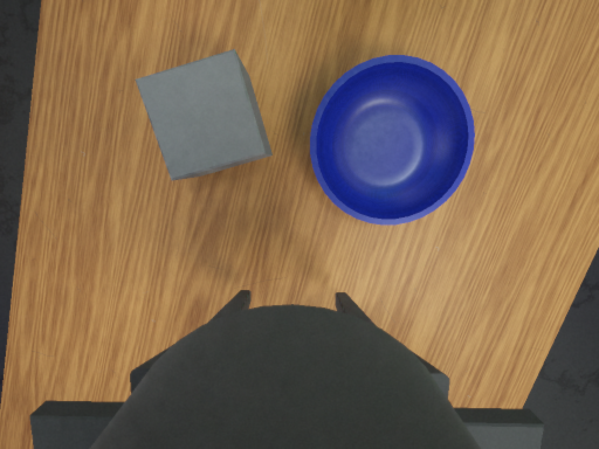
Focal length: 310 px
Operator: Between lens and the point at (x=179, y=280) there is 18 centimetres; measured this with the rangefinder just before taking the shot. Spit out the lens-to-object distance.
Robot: 18 centimetres.
